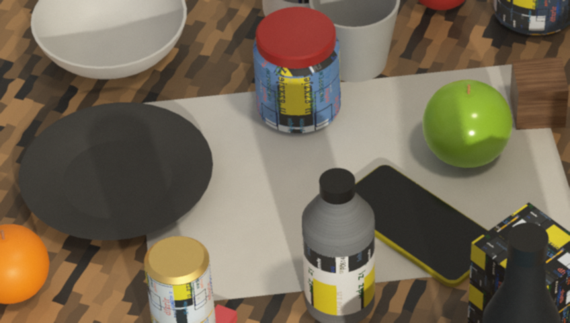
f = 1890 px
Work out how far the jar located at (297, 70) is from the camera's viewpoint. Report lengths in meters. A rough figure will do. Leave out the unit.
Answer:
1.8
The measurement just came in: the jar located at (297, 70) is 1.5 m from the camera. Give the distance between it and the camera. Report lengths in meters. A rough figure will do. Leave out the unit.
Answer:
1.5
